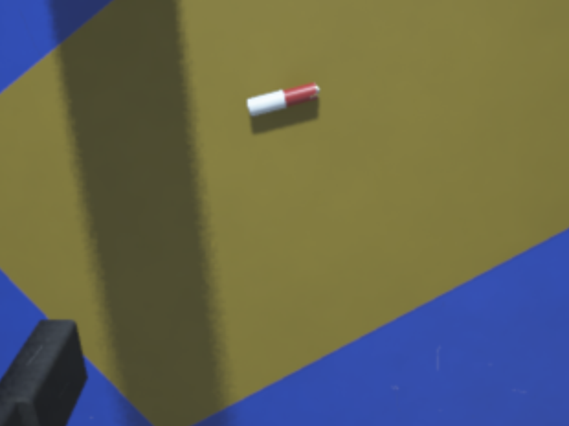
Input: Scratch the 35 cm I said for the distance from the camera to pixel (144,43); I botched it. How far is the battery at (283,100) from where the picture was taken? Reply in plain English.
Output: Relative to the camera, the battery at (283,100) sits at a depth of 35.6 cm.
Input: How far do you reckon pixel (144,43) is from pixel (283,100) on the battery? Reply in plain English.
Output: As the crow flies, pixel (283,100) on the battery to pixel (144,43) is 9.4 cm.
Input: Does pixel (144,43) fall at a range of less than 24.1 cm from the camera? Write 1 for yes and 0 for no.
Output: 0
